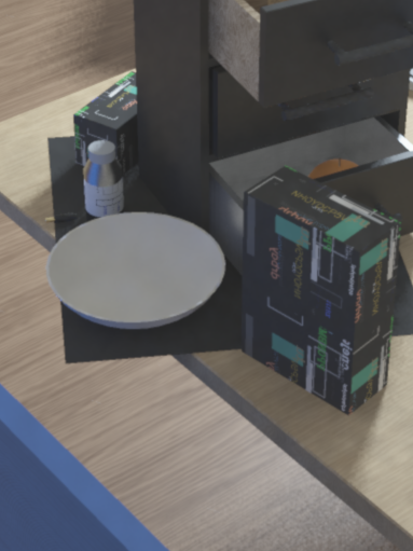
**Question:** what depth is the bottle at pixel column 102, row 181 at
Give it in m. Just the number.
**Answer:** 1.73

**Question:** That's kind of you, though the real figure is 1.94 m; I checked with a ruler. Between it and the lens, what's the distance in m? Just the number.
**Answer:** 1.94

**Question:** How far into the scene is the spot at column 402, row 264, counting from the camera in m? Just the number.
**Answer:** 1.92

